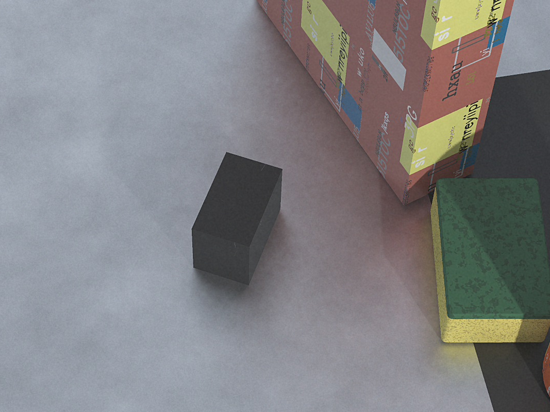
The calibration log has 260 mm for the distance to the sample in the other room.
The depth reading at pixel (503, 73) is 1045 mm.
